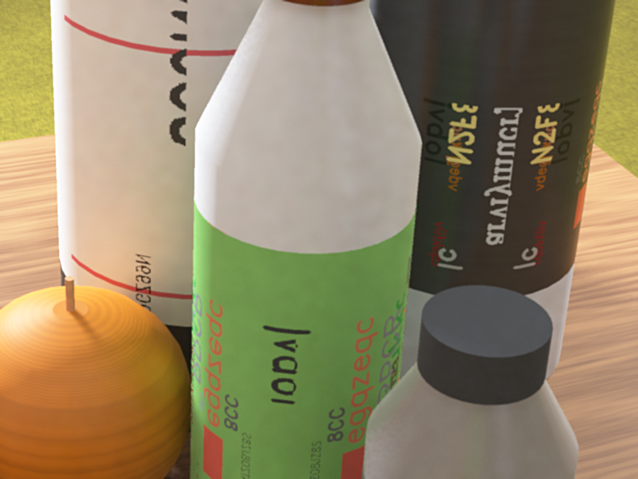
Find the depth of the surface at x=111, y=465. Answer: roughly 43.1 cm
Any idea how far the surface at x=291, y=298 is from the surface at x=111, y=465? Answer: roughly 7.6 cm
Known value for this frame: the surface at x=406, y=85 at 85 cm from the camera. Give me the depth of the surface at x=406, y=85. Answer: 85 cm
